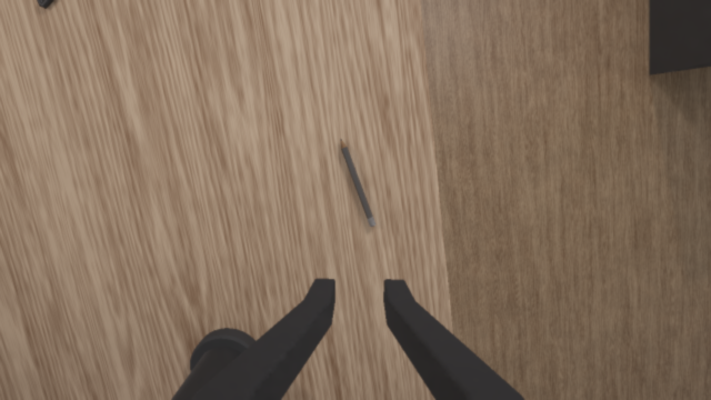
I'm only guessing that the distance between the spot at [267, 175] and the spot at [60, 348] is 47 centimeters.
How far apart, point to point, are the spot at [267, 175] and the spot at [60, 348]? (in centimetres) roughly 36 centimeters
